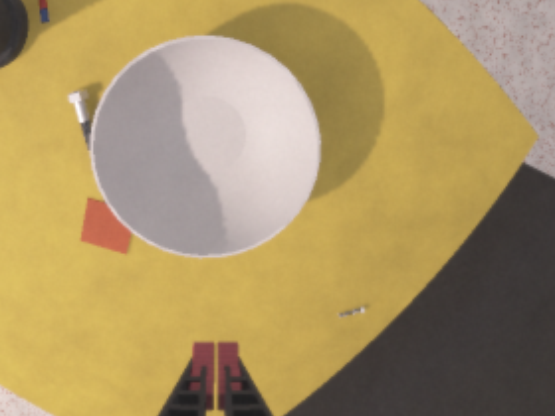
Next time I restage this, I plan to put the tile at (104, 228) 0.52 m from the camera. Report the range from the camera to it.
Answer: I'd say 0.414 m.
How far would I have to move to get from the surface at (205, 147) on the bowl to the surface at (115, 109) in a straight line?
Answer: roughly 0.099 m
